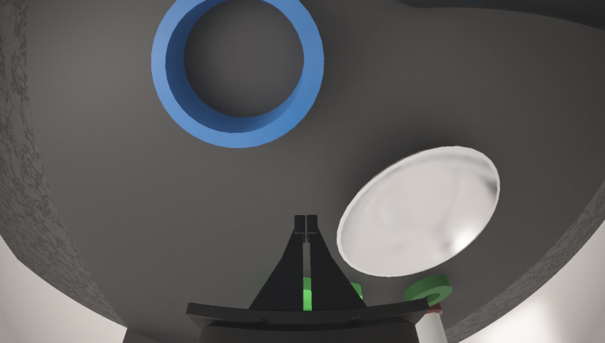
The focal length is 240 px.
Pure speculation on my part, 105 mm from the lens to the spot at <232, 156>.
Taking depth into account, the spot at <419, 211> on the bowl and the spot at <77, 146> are 327 mm apart.
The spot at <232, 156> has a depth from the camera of 169 mm.
